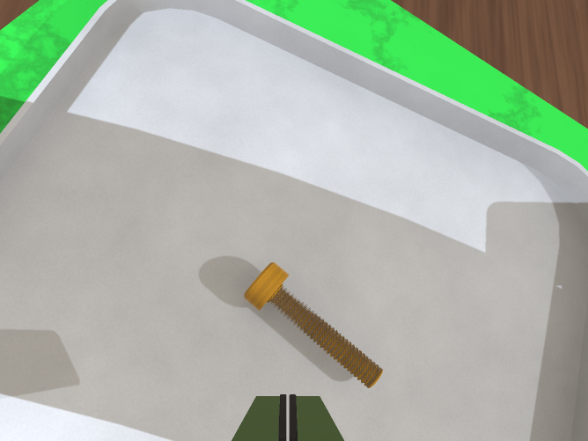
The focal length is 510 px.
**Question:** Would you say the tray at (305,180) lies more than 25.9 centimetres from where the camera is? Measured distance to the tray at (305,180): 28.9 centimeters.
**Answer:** yes

